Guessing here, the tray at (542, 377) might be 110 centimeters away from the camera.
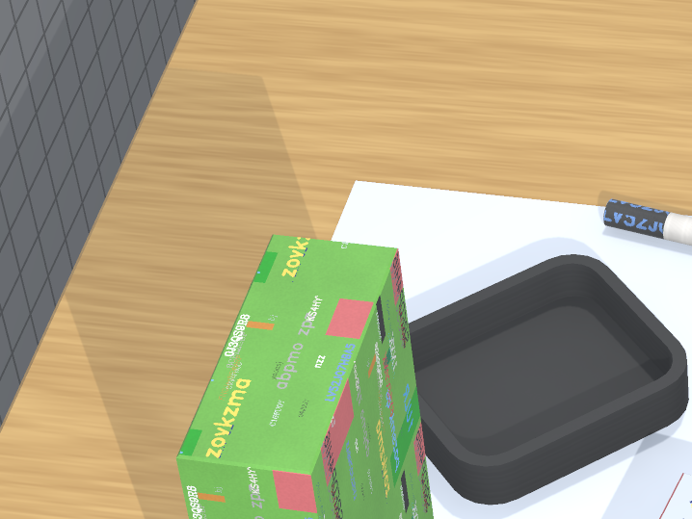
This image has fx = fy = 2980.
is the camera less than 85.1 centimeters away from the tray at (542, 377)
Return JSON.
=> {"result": false}
